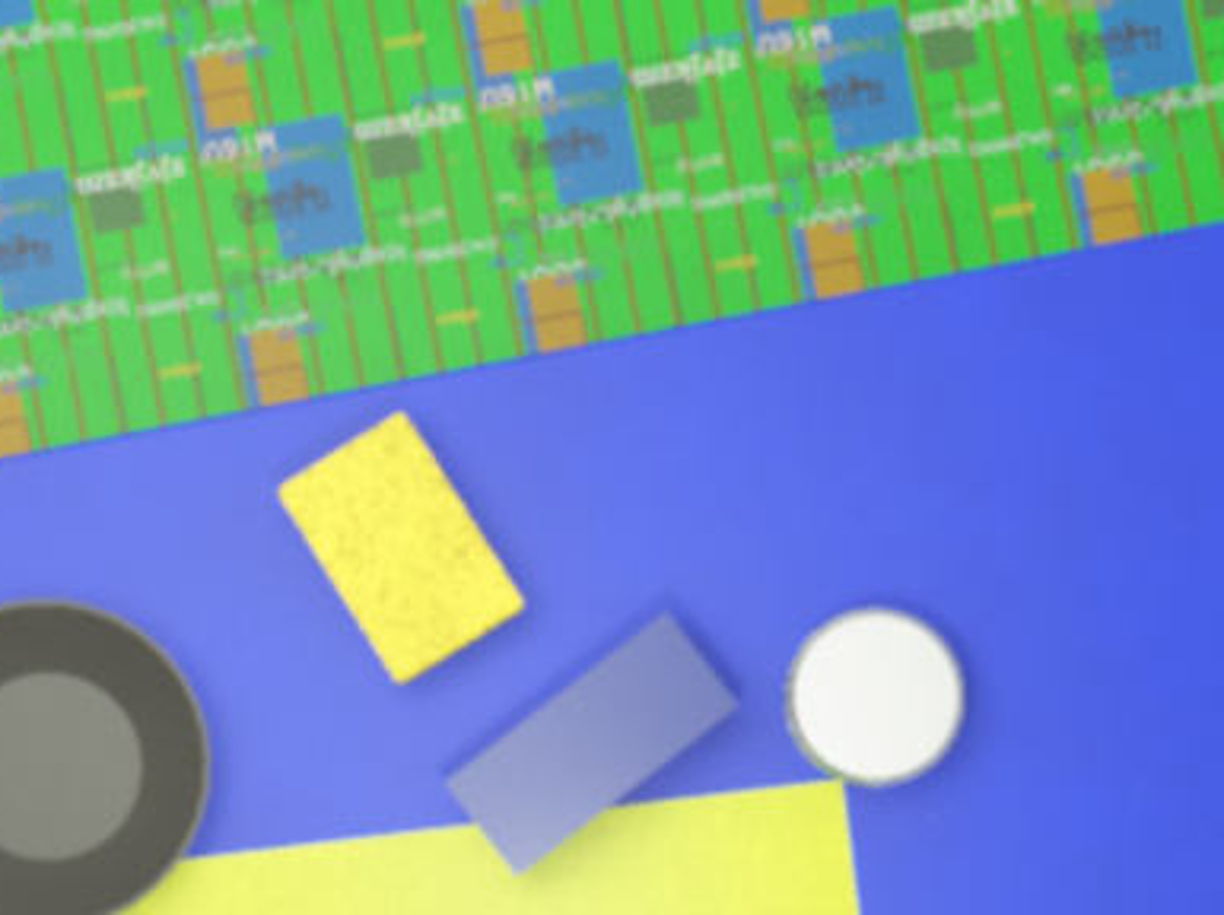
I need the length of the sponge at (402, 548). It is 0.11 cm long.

0.11 cm can't be right. It looks like about 0.11 metres.

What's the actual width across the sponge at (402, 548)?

The sponge at (402, 548): about 0.07 metres.

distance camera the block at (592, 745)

The block at (592, 745) sits about 2.06 metres away.

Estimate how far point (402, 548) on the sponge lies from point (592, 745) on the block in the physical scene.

Just about 0.13 metres.

